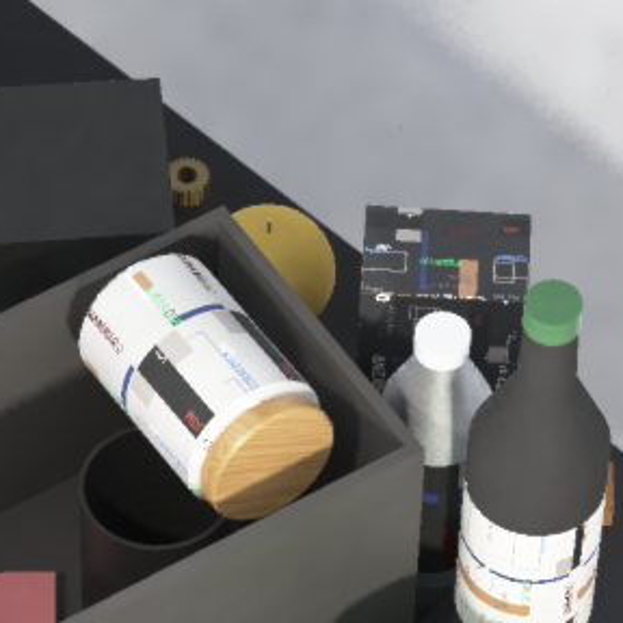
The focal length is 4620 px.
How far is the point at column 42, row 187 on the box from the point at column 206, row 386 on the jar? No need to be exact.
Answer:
1 ft
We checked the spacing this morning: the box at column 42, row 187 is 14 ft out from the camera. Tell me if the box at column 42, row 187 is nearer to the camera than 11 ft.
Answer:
no
